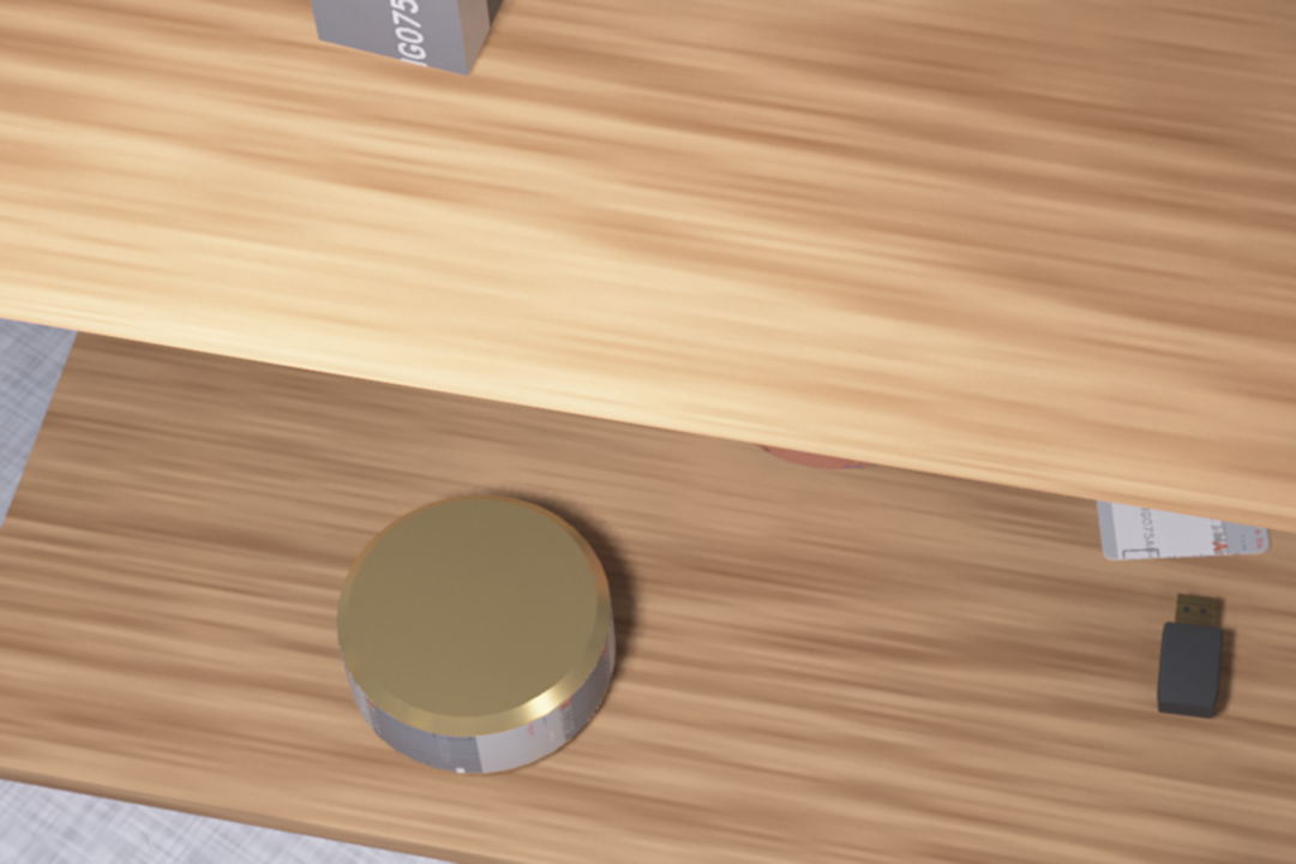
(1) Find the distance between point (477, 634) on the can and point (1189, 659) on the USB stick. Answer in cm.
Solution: 22.3 cm
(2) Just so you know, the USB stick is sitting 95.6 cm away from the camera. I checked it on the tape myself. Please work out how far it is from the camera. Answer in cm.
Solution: 95.6 cm
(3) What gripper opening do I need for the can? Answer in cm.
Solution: 8.3 cm
